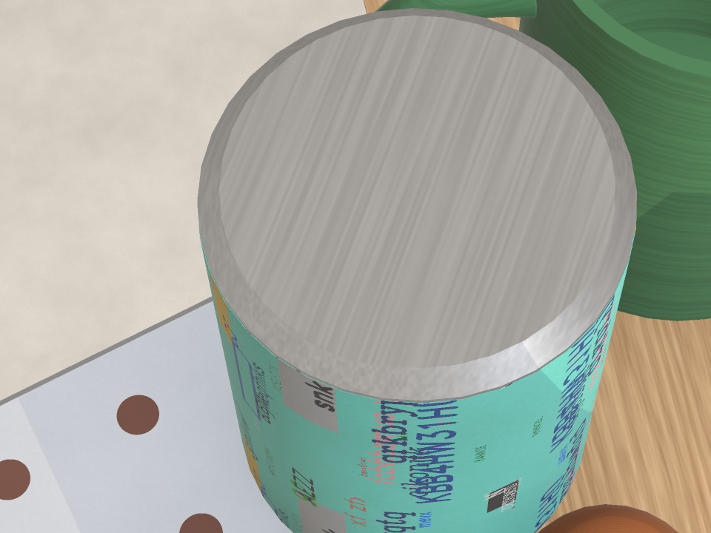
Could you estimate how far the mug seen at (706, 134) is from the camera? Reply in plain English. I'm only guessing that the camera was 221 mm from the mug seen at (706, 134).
368 mm or so.
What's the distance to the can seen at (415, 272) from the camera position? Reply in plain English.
Close to 329 mm.
